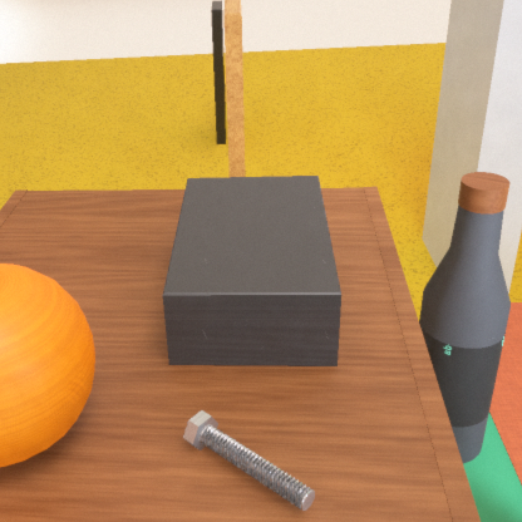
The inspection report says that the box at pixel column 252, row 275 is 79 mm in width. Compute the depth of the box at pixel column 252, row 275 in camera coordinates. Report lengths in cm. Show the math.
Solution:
True size = 7.9 cm, as given
Edges: (168, 271), (335, 271)
Apparent size = 335 - 168 = 167 px
Focal length ≈ 690 px
Distance from the camera = focal length × true size / apparent size = 690 × 7.9 / 167 = 32.6 cm
